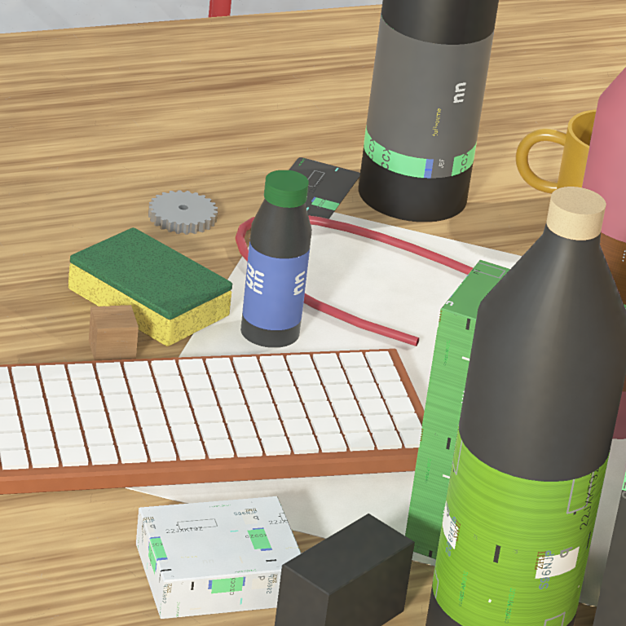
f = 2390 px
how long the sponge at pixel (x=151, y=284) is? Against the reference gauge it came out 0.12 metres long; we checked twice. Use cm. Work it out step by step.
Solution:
Actual span = 12.0 cm, as given
Answer: 12.0 cm
